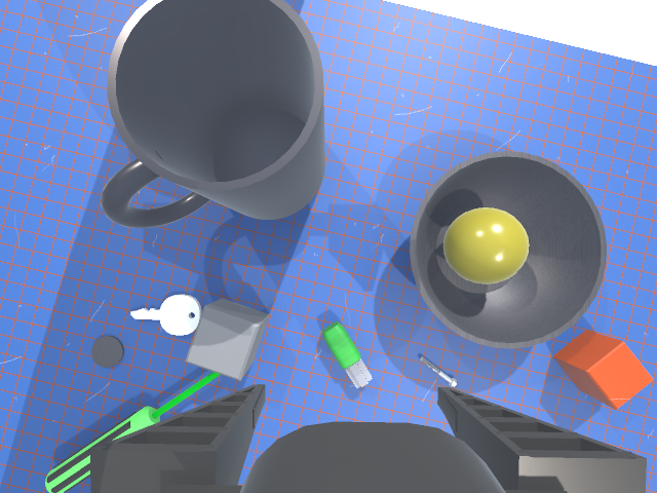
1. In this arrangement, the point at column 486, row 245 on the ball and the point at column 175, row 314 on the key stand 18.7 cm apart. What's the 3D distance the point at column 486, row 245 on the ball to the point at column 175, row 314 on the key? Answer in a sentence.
The distance from the point at column 486, row 245 on the ball to the point at column 175, row 314 on the key is 18.7 cm.
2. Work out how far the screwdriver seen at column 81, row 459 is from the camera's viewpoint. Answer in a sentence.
Along the camera's viewing axis, the screwdriver seen at column 81, row 459 is 18.5 cm out.
